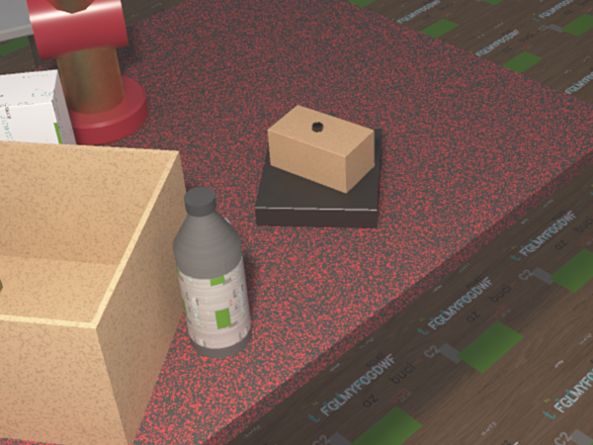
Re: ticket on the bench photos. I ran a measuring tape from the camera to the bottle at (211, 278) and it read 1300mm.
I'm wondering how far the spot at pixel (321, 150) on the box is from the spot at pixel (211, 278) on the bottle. 386mm
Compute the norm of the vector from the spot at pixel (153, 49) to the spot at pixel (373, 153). 704mm
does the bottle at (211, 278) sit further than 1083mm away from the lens yes
